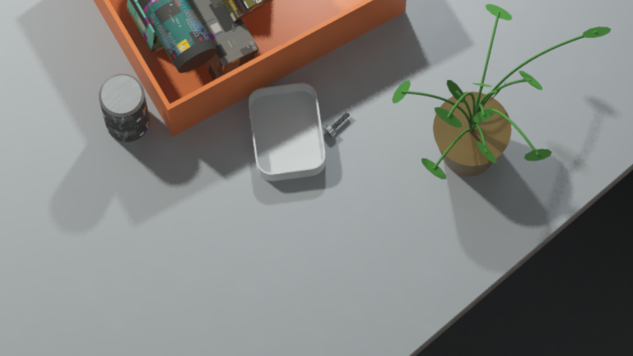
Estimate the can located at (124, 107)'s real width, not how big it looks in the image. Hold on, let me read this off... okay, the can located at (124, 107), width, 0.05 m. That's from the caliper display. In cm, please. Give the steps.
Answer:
Actual span = 5.0 cm, as given
There's nothing to calculate: the width is 5.0 cm.
